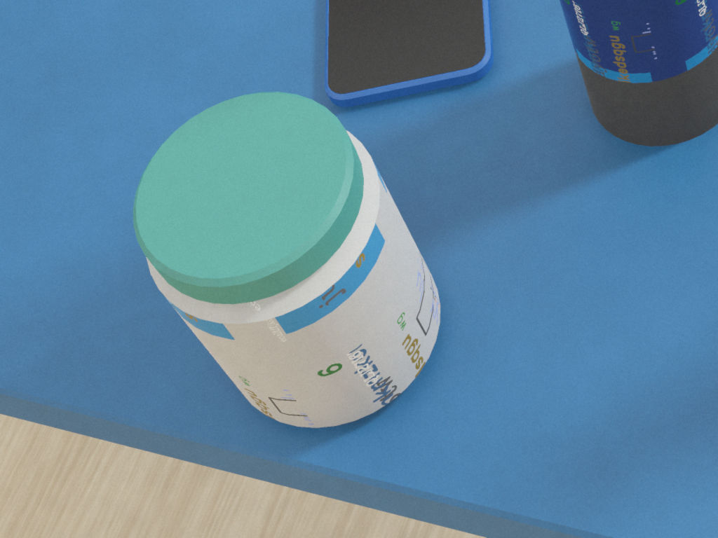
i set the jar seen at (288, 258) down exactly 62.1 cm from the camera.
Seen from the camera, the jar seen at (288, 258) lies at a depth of 62.1 cm.
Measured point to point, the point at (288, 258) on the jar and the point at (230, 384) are 15.7 cm apart.
